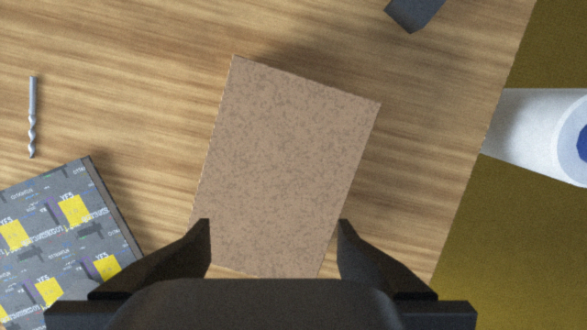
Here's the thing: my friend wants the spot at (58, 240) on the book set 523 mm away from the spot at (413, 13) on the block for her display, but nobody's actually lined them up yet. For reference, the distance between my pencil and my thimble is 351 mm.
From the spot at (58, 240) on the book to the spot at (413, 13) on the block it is 377 mm.
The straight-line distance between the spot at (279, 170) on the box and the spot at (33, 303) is 298 mm.
